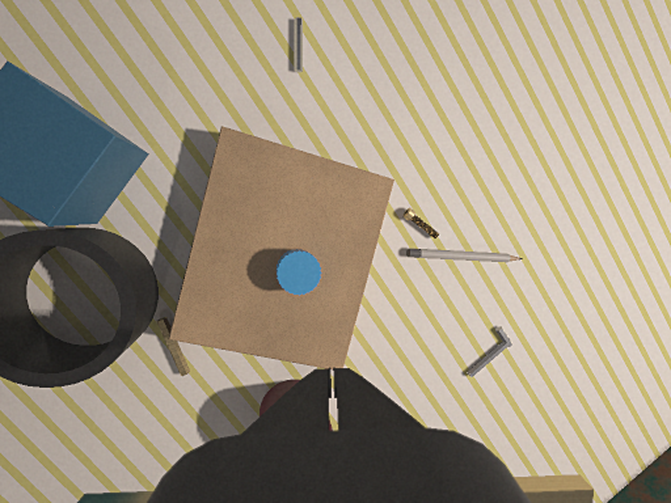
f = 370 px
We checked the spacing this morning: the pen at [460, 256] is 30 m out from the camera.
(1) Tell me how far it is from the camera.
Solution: I think there's been a mix-up: it looks like 30.3 centimetres, not 30 m.
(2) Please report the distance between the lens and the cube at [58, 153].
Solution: Approximately 19.5 centimetres
